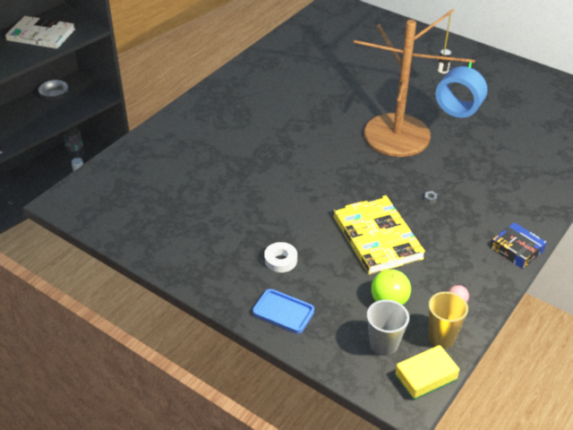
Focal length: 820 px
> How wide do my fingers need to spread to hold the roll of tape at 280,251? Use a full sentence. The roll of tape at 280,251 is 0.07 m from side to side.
The width of the roll of tape at 280,251 is 0.07 m.
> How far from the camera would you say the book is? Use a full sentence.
The distance between the lens and the book is 1.93 m.
